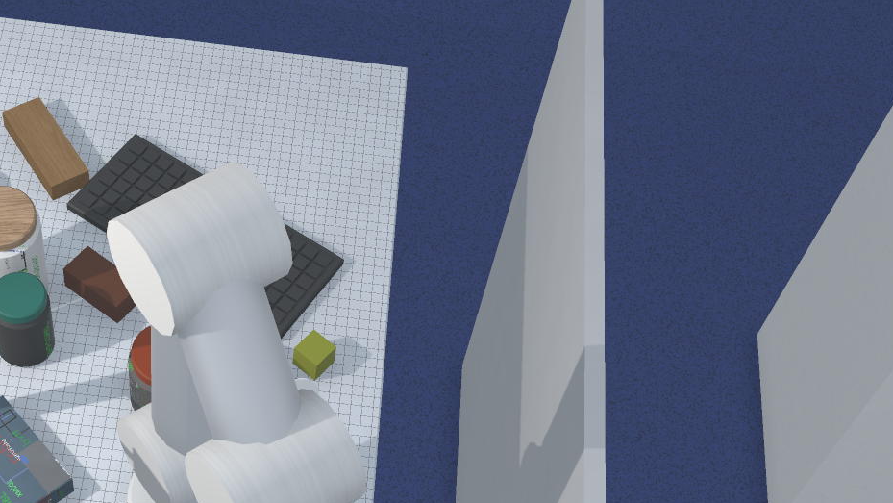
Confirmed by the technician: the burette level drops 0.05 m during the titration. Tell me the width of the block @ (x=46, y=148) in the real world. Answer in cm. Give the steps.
Distance from the camera ≈ 186.6 cm
Opposite edges: (26, 160), (64, 135)
Span in pixels = sqrt((64 - 26)^2 + (160 - 135)^2) = 45 px
Focal length ≈ 1590 px
Actual span = distance from the camera * span in pixels / focal length = 186.6 * 45 / 1590 = 5.3 cm
